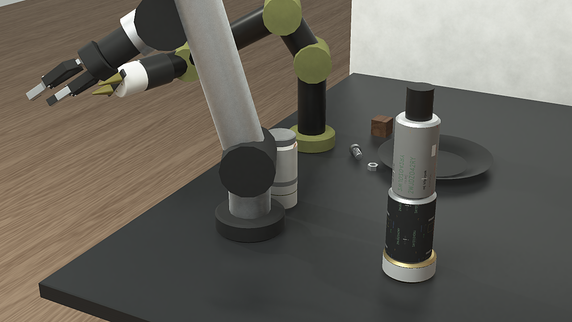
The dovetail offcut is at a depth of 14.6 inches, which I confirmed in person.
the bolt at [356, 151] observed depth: 65.8 inches
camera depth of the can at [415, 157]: 45.4 inches
